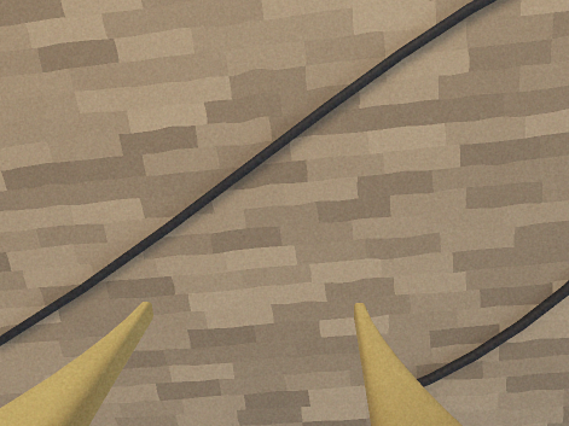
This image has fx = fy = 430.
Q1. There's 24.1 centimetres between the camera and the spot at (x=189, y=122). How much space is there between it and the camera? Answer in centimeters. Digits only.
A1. 24.1

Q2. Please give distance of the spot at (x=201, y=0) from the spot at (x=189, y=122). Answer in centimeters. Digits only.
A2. 6.5

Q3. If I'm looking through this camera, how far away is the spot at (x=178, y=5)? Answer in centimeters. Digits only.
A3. 22.1

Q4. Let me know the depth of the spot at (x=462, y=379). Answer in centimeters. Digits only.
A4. 28.3

